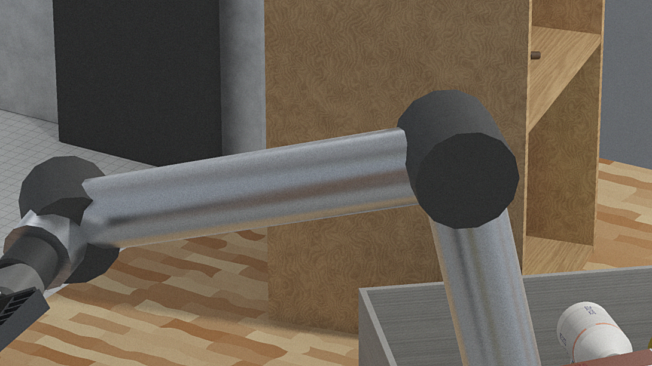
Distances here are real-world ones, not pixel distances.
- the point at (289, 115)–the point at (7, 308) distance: 0.72 m
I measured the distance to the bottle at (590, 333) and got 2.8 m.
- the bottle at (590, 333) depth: 2.8 m
